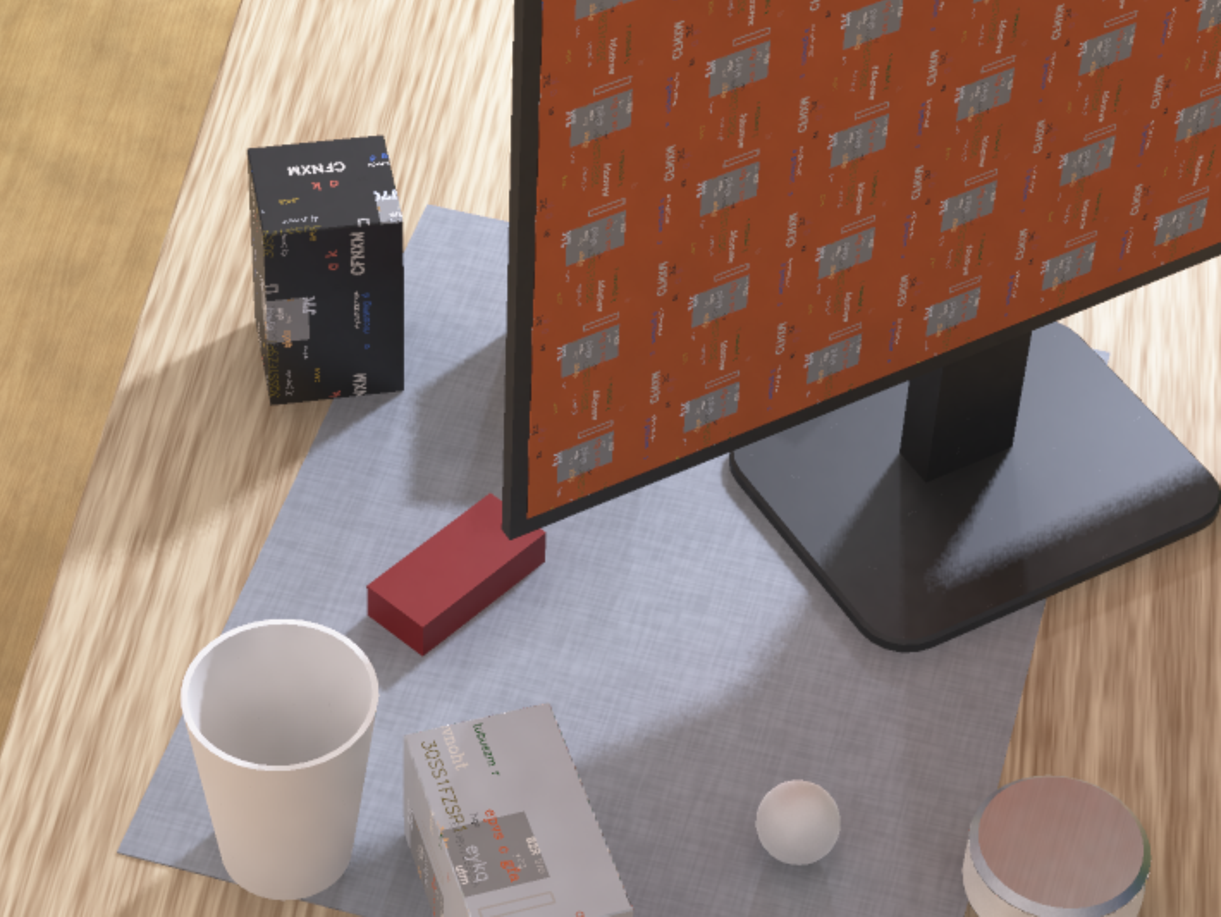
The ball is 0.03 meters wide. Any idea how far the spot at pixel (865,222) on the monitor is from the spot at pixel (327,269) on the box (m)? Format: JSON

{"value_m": 0.24}

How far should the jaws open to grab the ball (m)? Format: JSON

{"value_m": 0.03}

